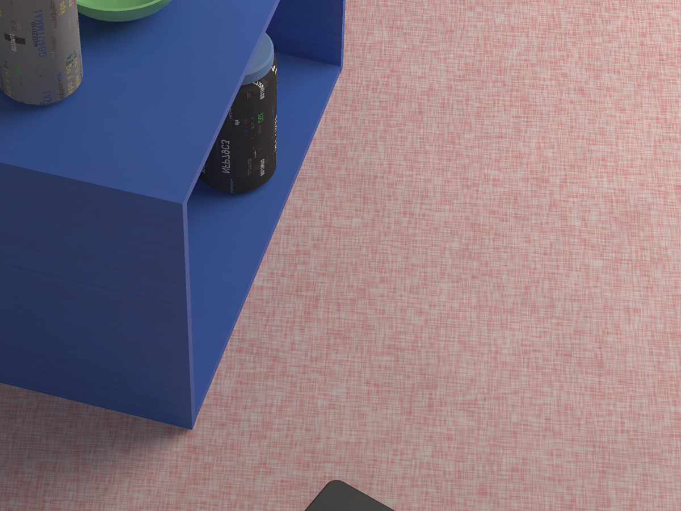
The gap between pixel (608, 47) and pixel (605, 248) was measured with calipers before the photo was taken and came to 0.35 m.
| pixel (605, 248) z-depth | 2.47 m |
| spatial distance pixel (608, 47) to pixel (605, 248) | 0.35 m |
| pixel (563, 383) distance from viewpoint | 2.33 m |
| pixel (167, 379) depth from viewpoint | 2.22 m |
